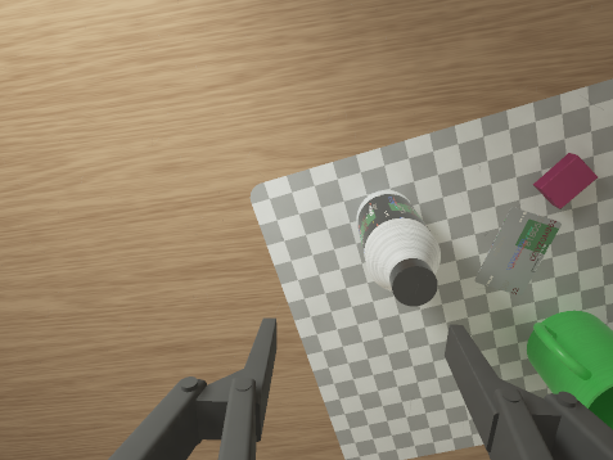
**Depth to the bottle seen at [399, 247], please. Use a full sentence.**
In camera coordinates, the bottle seen at [399, 247] has a depth of 11.5 inches.

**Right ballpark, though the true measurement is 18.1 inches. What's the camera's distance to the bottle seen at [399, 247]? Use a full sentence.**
Measured from the camera, the bottle seen at [399, 247] is 18.1 inches away.

